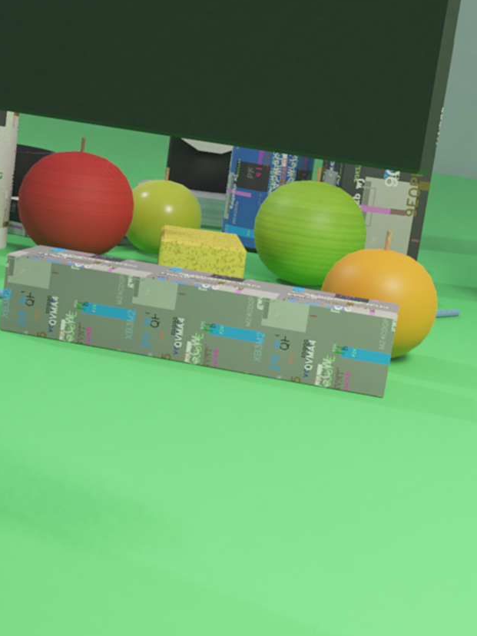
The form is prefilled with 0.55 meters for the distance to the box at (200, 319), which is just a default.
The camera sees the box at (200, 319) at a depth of 0.48 meters.
